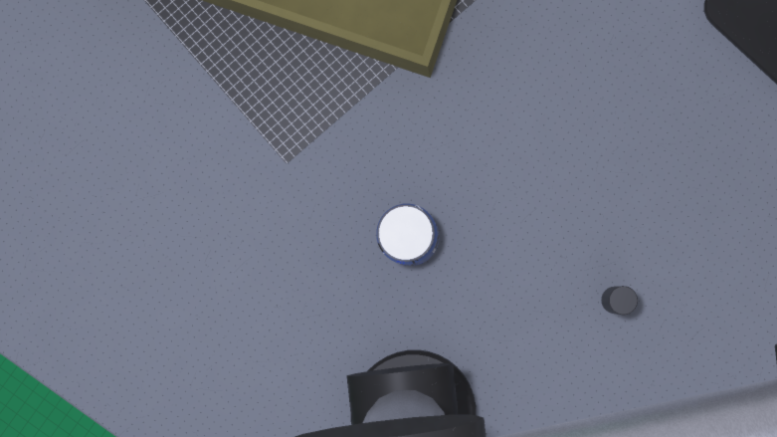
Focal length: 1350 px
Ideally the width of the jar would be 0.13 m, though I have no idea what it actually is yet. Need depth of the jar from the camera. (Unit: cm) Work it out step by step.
Real span ≈ 6.4 cm
Edges: (380, 220), (436, 248)
Span in pixels = √((436 − 380)² + (248 − 220)²) = 63 px
Depth = focal length × real span / span in pixels = 1350 × 6.4 / 63 = 137.1 cm
